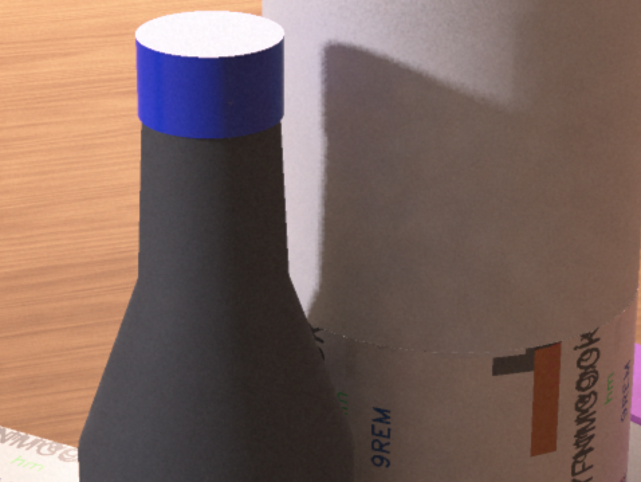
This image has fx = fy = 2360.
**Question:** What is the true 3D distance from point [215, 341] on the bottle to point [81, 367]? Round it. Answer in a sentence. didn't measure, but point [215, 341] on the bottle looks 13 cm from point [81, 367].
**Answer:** It comes to 39 cm.

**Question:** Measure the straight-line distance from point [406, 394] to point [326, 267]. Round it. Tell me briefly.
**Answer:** Just about 3 cm.

